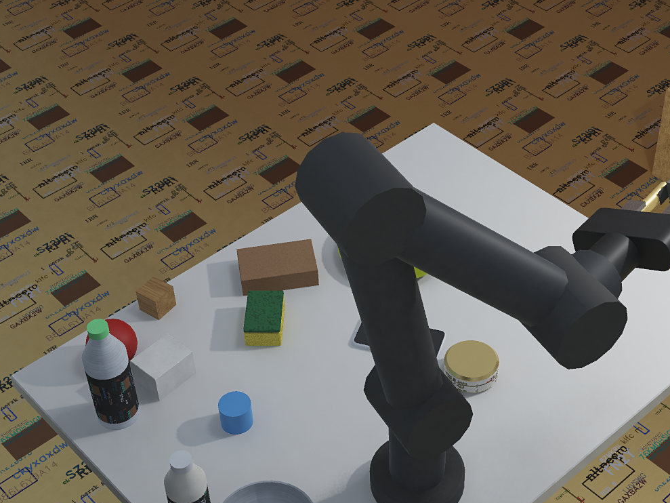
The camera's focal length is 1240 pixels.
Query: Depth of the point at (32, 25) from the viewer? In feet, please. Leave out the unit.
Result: 13.8
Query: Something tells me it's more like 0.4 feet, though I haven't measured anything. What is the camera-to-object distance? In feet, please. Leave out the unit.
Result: 13.8
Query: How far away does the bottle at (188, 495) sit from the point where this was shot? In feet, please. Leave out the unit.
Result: 5.5
